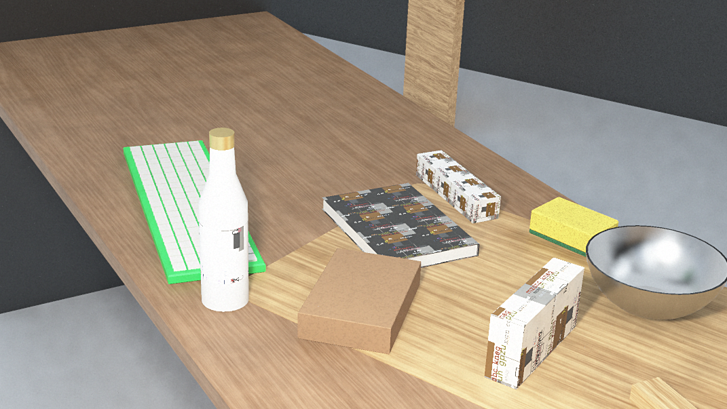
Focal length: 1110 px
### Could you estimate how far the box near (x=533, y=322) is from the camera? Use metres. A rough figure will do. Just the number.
1.2

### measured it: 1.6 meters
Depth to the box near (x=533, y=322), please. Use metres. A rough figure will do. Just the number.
1.6

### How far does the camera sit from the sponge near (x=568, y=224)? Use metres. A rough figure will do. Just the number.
2

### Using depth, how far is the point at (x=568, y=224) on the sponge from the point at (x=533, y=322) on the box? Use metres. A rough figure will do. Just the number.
0.4

